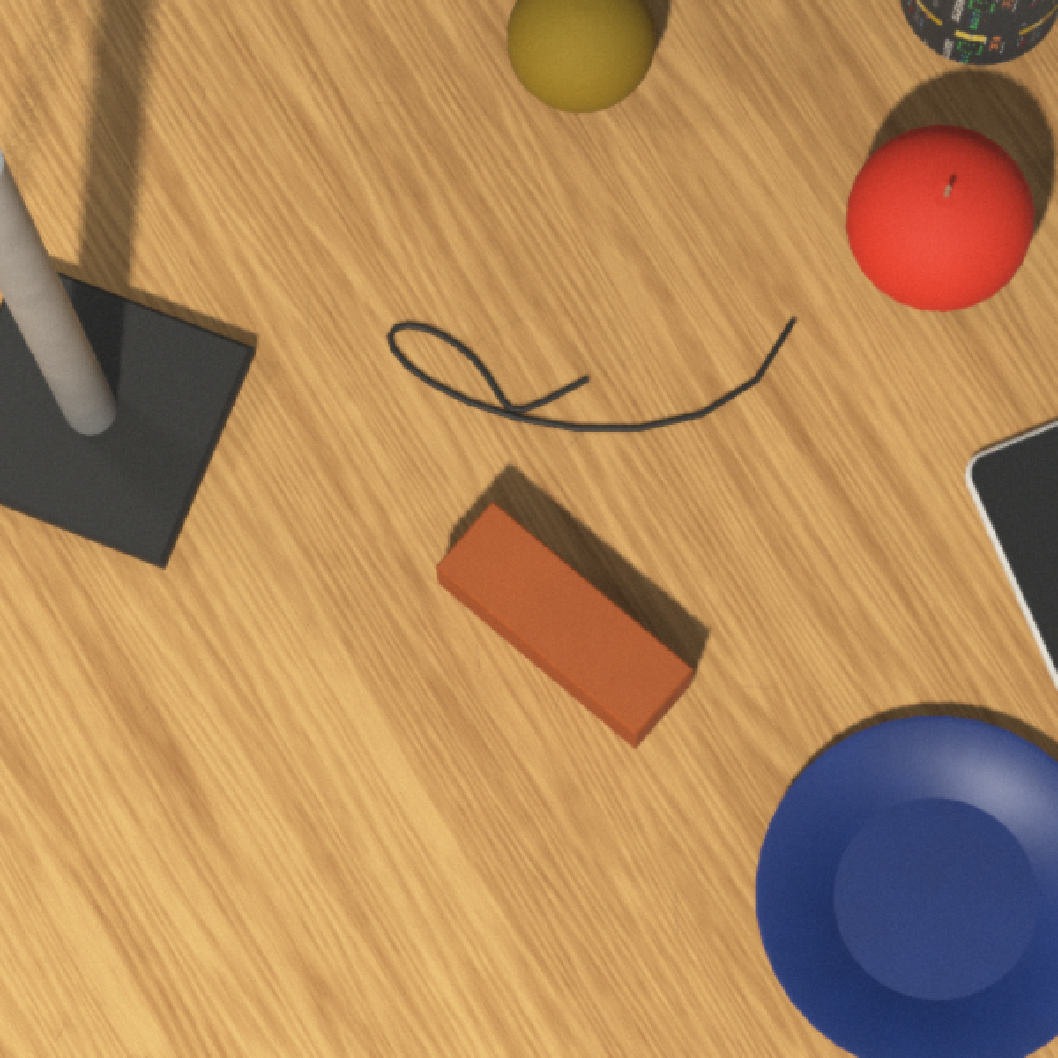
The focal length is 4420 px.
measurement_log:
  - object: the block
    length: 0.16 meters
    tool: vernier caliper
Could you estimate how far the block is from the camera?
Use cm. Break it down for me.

Physical size ≈ 16.0 cm (from the question)
Endpoints: (461, 539), (668, 712)
Size in pixels = √((668 − 461)² + (712 − 539)²) = 270 px
Depth = focal length × physical size ÷ size in pixels = 4420 × 16.0 ÷ 270 = 261.9 cm
